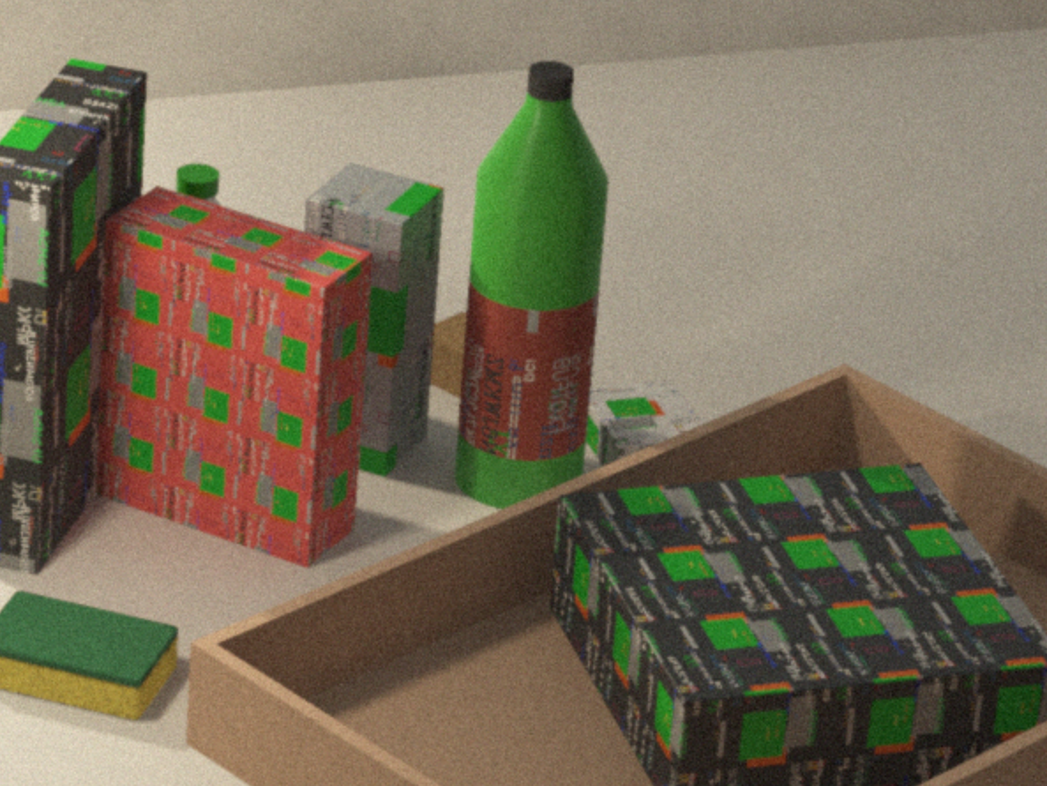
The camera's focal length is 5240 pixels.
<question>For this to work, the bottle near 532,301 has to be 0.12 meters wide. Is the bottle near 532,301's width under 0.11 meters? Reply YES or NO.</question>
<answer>YES.</answer>
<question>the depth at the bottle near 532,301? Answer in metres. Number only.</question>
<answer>3.49</answer>
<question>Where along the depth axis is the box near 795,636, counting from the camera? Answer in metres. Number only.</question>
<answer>3.26</answer>
